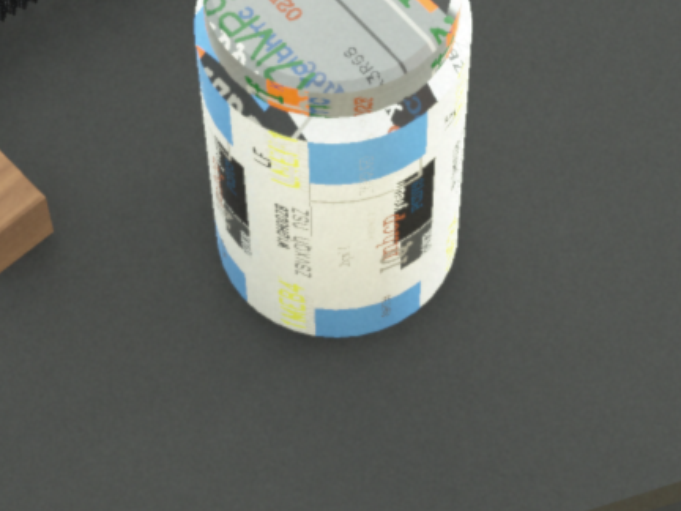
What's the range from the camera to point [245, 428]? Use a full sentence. Along the camera's viewing axis, point [245, 428] is 66.8 centimetres out.
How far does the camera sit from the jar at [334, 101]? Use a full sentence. The depth at the jar at [334, 101] is 57 centimetres.
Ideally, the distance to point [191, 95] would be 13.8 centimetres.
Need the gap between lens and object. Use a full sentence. In camera coordinates, point [191, 95] has a depth of 71.5 centimetres.
